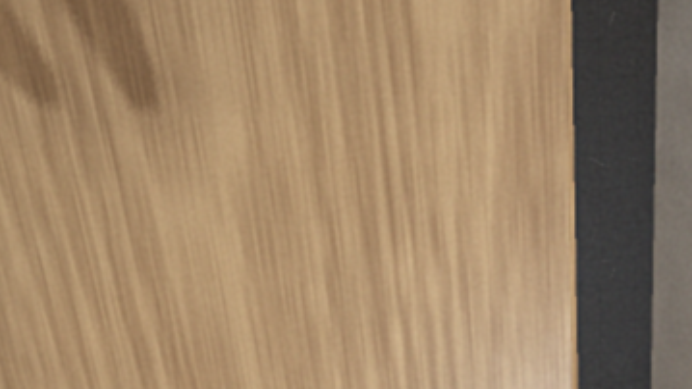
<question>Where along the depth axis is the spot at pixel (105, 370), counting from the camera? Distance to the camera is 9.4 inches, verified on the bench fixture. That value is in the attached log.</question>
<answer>9.4 inches</answer>
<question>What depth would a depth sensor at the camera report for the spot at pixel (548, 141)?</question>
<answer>8.2 inches</answer>
